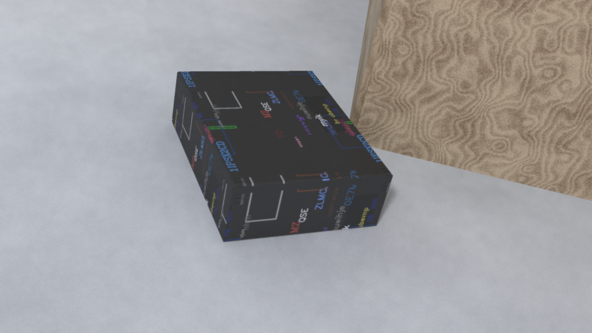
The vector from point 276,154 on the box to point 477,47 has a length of 4.5 inches.
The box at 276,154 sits 11.6 inches from the camera.
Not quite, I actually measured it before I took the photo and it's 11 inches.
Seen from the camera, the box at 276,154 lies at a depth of 11 inches.
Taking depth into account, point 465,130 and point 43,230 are 7.7 inches apart.
